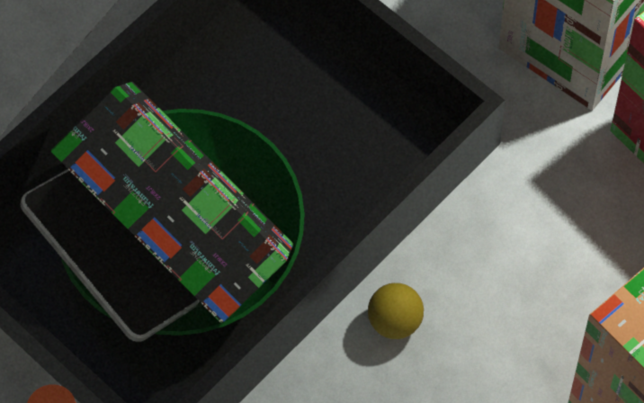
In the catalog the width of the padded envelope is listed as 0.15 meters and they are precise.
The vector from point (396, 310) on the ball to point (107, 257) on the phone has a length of 0.22 meters.
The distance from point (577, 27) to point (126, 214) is 0.38 meters.
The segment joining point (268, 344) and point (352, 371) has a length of 0.08 meters.
